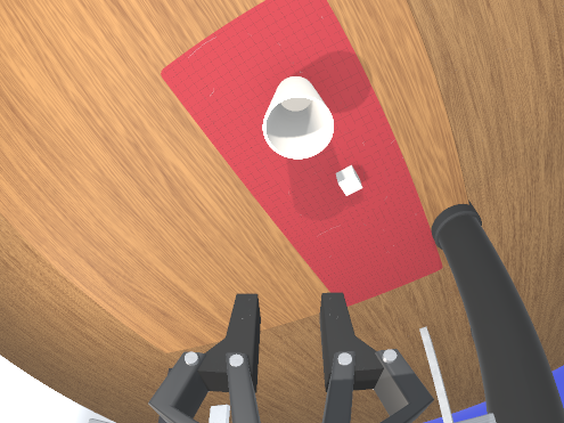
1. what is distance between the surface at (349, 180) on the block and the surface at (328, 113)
6.1 in
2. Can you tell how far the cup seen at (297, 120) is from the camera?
15.1 in
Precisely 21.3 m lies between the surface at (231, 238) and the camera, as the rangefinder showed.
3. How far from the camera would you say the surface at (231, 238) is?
About 21.3 in, going by the photo. Is 21.3 m a typo?
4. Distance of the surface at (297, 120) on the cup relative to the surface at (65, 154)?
14.3 in
